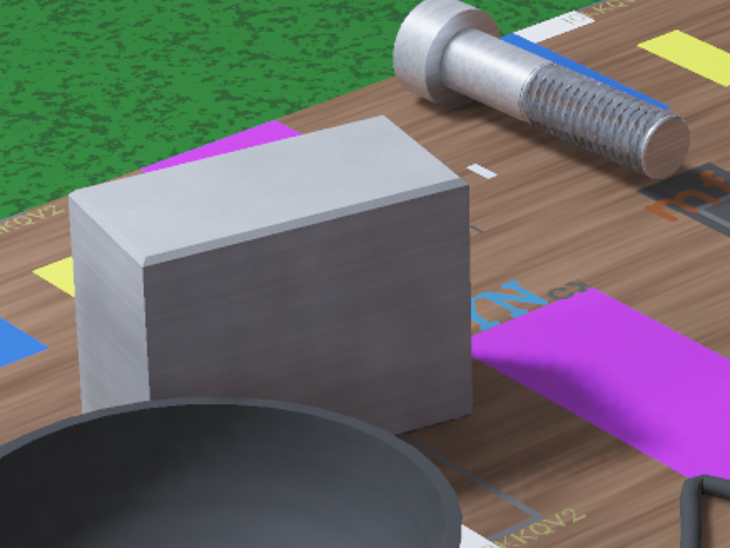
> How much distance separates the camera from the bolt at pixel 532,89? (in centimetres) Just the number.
99.3
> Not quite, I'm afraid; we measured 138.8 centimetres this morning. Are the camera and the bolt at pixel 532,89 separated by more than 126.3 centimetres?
yes
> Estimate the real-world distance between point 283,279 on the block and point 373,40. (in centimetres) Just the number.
243.9
